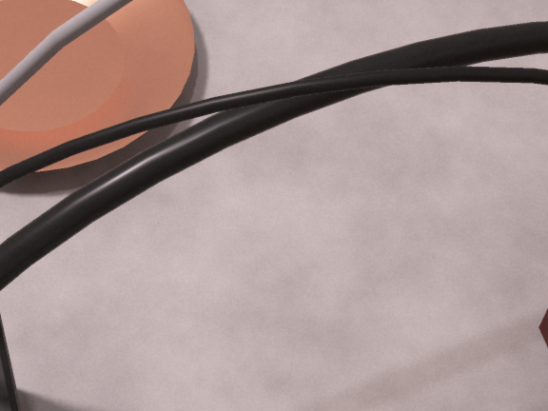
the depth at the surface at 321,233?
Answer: approximately 59.5 centimeters
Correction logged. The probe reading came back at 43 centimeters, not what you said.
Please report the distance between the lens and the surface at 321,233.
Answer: 43 centimeters
